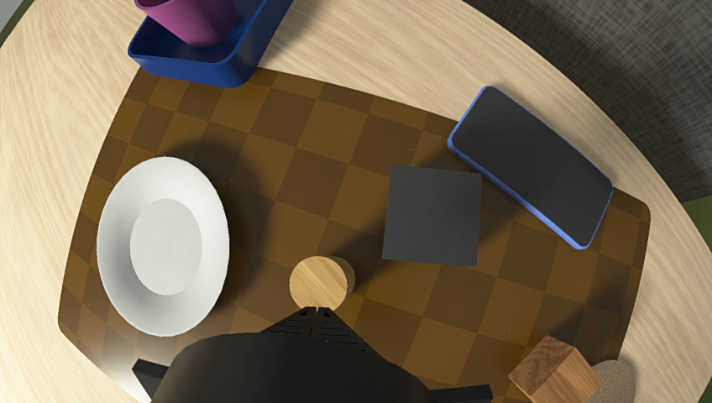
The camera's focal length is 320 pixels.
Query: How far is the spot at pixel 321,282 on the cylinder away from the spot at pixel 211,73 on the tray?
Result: around 19.2 cm
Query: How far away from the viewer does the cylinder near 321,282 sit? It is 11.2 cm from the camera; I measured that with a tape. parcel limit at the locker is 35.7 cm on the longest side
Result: 11.2 cm
